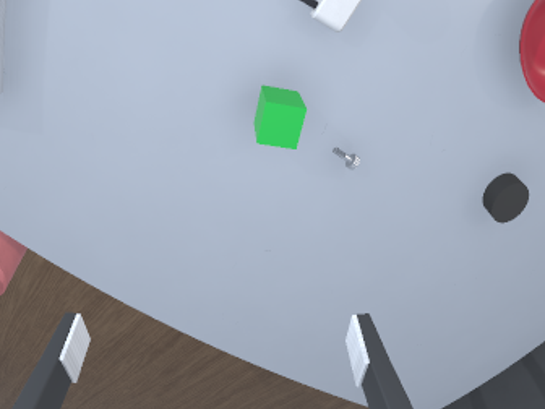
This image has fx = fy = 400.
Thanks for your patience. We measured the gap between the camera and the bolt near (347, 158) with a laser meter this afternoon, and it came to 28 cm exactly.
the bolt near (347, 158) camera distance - 28 cm
